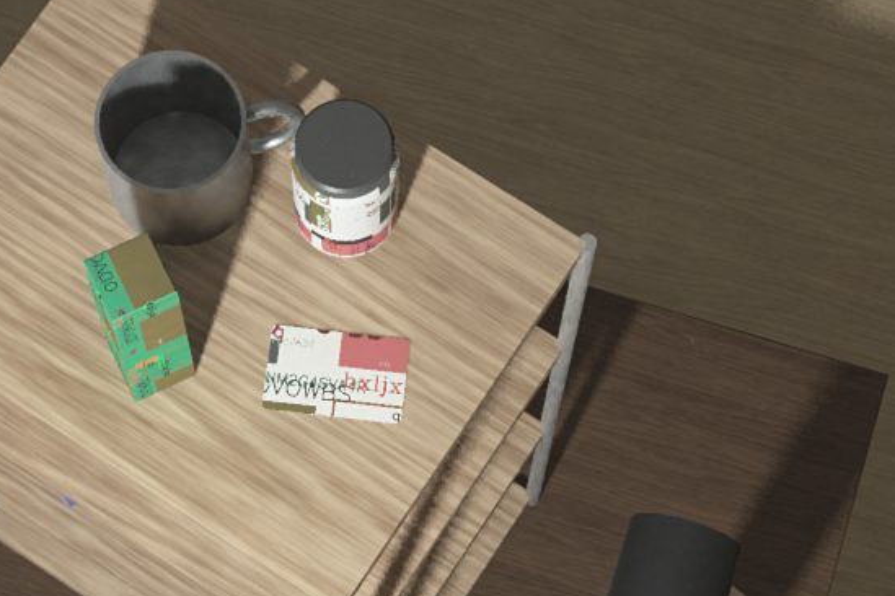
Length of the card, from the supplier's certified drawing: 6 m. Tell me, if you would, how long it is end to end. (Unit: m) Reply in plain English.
6 m can't be right. It looks like about 0.08 m.
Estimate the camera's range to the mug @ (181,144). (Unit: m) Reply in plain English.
It's about 1.89 m away.
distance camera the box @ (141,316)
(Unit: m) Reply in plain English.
Depth: 1.69 m.
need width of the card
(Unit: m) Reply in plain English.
It measures about 0.05 m.
